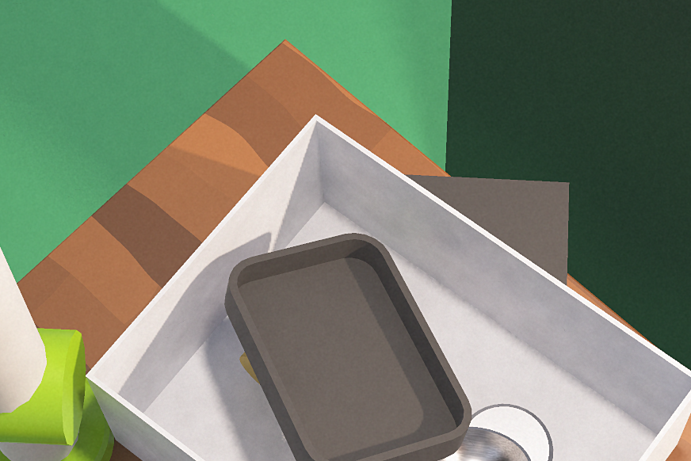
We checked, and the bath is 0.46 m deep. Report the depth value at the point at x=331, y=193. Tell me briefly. Maybe 1.72 m.
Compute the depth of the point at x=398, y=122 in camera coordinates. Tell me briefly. It's about 2.79 m away.
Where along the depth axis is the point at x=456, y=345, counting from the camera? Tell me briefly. Maybe 1.69 m.
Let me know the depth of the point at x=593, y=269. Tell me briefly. It's about 2.41 m away.
